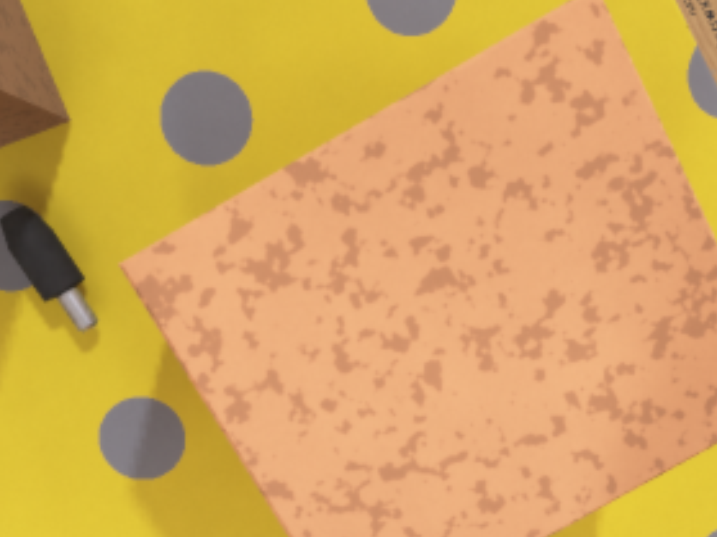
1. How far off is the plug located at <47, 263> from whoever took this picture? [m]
Approx. 0.167m.
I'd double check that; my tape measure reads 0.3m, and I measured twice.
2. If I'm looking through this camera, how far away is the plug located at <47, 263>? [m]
0.3m.
